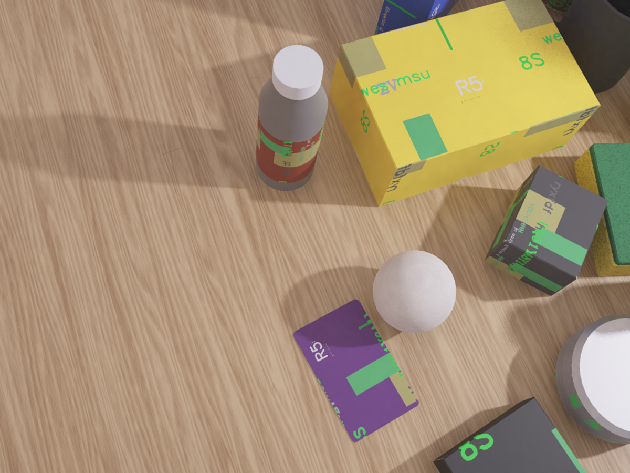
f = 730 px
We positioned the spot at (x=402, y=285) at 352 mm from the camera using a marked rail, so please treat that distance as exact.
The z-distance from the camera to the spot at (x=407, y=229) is 406 mm.
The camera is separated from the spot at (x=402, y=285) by 352 mm.
